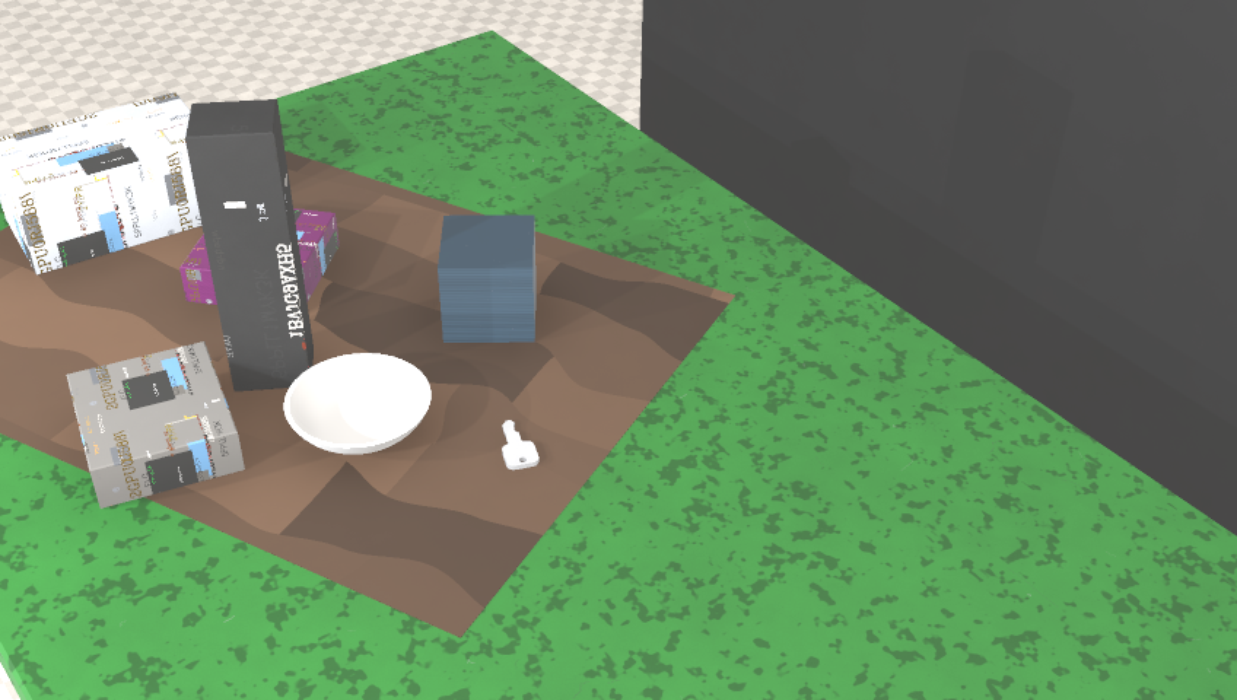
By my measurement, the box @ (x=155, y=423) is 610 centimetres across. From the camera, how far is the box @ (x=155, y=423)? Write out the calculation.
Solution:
610 centimetres can't be right, so I'll go by the picture.
Real span ≈ 7.6 cm
Edges: (82, 441), (226, 405)
Apparent span = √((226 - 82)² + (441 - 405)²) = 148 px
Focal length ≈ 1490 px
Distance = focal length · real span / apparent span = 1490 · 7.6 / 148 = 76.5 cm
